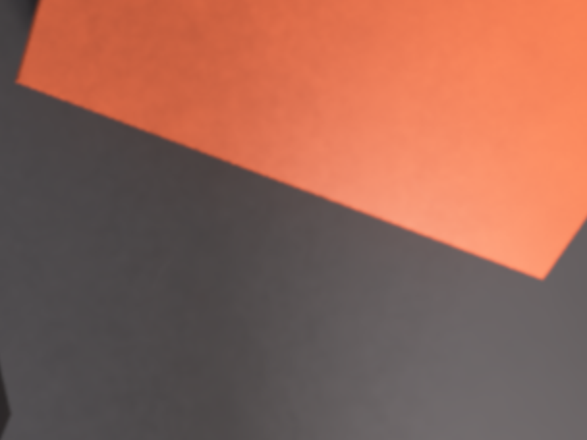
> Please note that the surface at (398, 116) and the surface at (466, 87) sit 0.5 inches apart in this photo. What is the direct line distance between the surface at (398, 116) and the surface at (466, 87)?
0.5 inches
